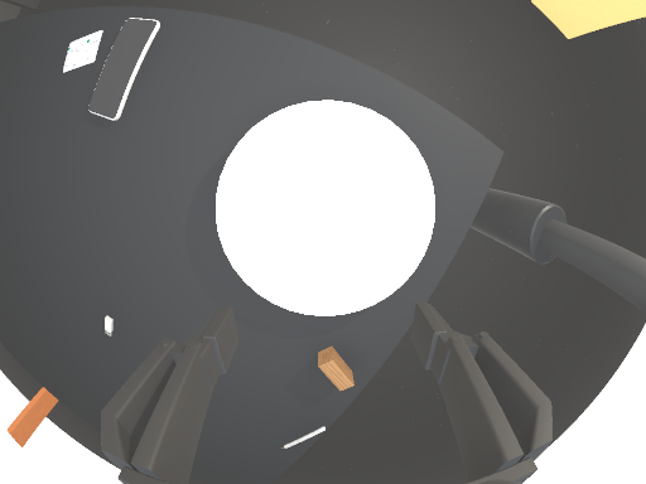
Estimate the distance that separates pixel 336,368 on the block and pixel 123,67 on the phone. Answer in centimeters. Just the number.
48
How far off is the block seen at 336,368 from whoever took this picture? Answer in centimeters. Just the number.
31
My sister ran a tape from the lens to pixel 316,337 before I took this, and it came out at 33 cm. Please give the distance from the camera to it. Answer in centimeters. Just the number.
33
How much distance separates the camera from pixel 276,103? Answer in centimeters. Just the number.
25
